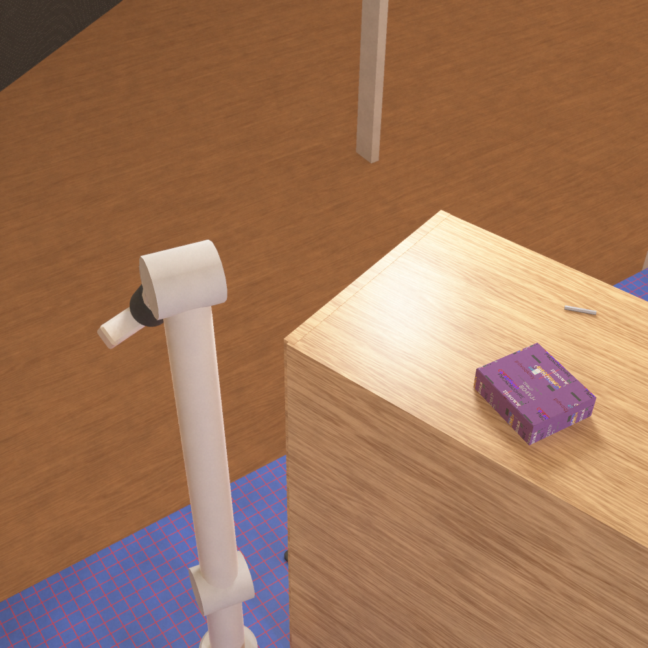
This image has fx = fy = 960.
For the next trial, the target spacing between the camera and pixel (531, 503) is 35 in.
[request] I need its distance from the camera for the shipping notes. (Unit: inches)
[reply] 34
